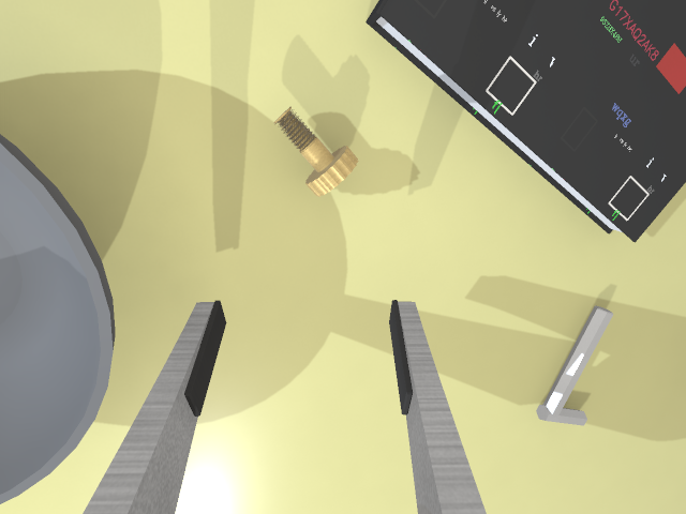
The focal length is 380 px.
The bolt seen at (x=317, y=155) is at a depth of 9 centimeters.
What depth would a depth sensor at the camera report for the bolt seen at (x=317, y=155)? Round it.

That's 9 centimeters.

